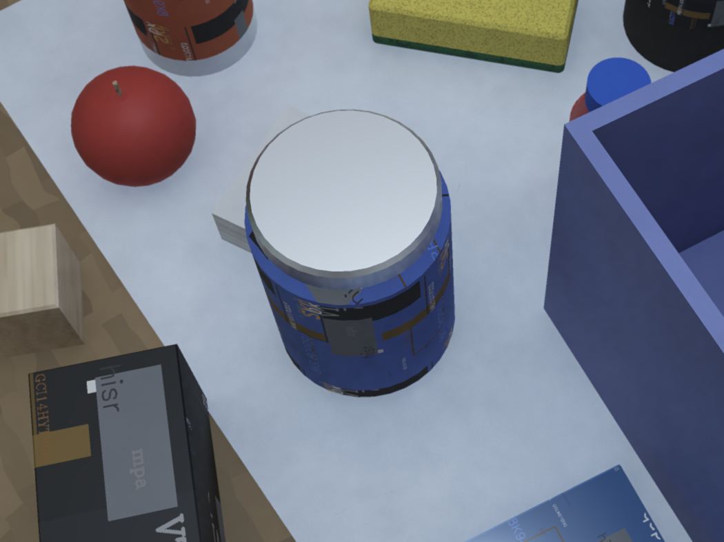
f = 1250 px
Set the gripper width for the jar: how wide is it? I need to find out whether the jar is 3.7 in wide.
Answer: 3.3 in.
